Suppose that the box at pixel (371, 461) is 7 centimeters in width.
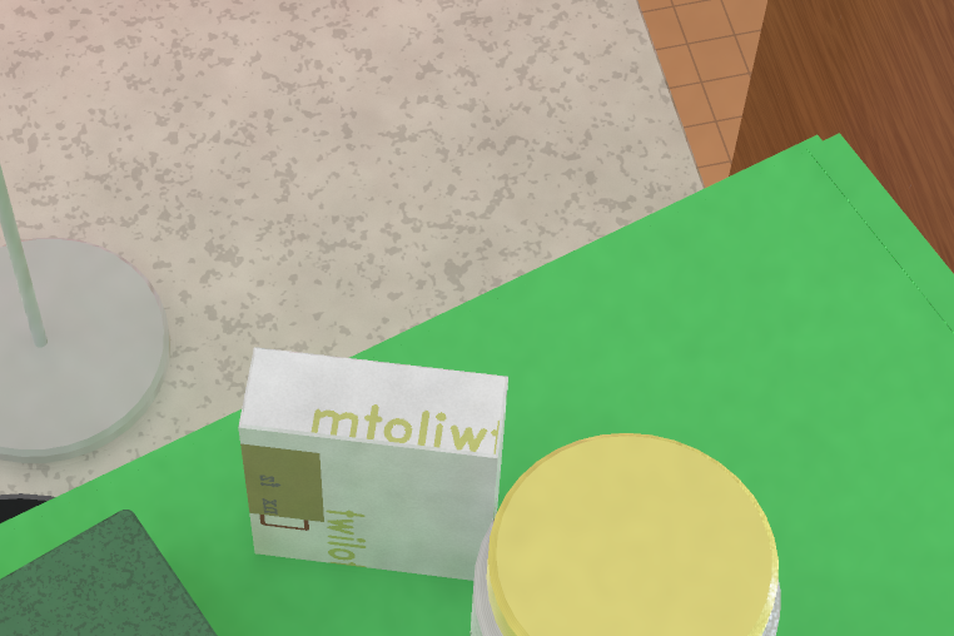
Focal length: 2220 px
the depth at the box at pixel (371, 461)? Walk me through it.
Physical size ≈ 7.0 cm (as stated)
Endpoints: (242, 449), (498, 479)
Size in pixels = √((498 - 242)² + (479 - 449)²) = 258 px
Distance = focal length × physical size / size in pixels = 2220 × 7.0 / 258 = 60.2 cm
